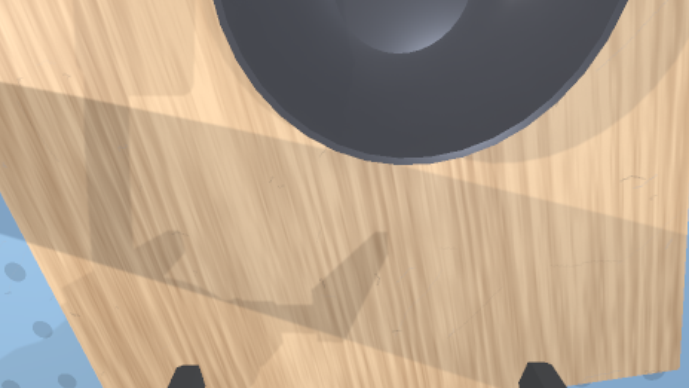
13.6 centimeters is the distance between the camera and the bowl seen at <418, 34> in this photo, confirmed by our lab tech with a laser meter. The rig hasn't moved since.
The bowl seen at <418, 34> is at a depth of 13.6 centimeters.
